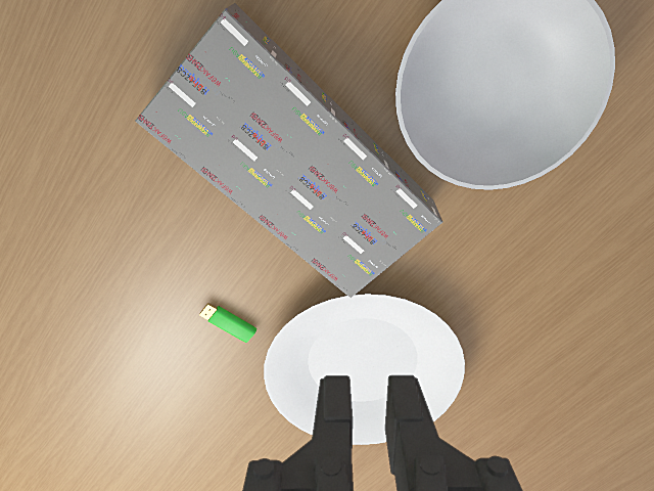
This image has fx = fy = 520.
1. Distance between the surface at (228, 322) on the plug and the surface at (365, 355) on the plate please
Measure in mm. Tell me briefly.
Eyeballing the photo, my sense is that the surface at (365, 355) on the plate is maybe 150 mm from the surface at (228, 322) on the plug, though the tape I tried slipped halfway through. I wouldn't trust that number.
I get 127 mm.
